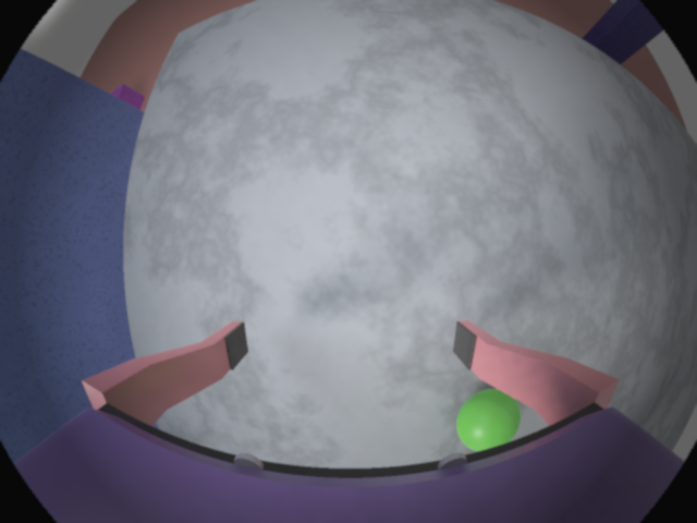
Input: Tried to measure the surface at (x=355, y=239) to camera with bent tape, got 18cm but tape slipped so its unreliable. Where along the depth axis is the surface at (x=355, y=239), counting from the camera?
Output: 13.5cm
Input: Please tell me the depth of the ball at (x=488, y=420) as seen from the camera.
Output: 9.7cm
